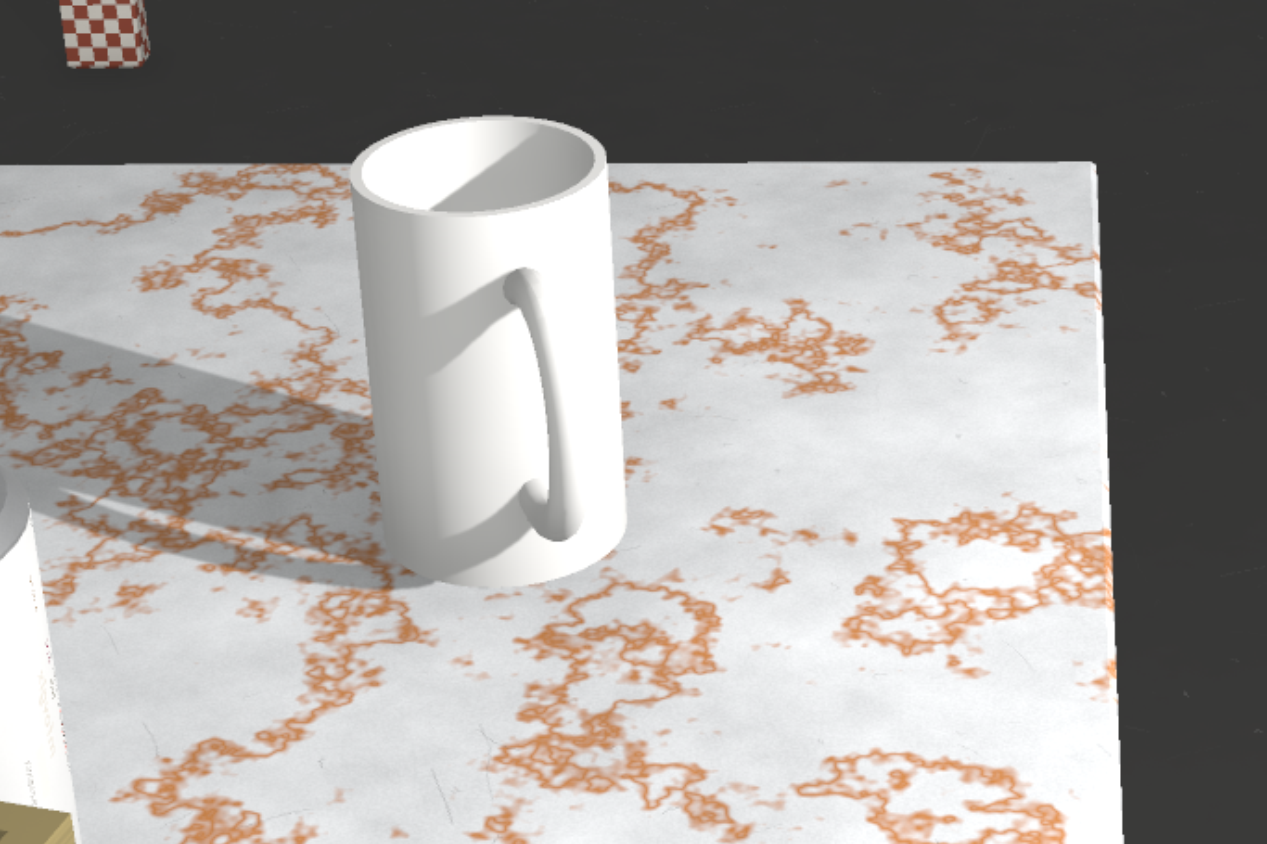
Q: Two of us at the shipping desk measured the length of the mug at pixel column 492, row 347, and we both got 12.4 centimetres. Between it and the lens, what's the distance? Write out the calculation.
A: Physical size = 12.4 cm (given)
Edge pixels: (475, 117), (502, 587)
Size in the image = sqrt((502 - 475)^2 + (587 - 117)^2) = 471 px
Focal length ≈ 3220 px
Depth = focal length * physical size / size in the image = 3220 * 12.4 / 471 = 84.8 cm
